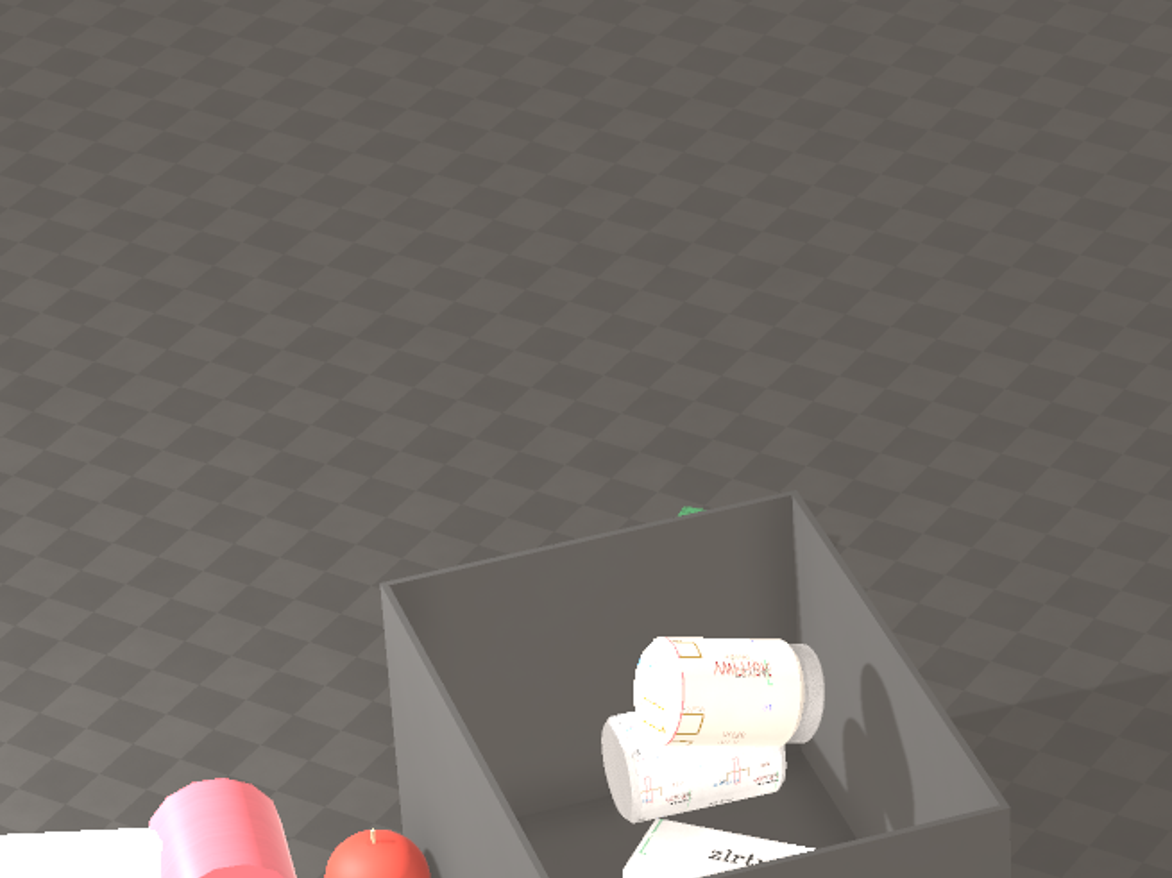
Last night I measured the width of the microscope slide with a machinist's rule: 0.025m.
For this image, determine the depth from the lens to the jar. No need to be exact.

about 3.6m

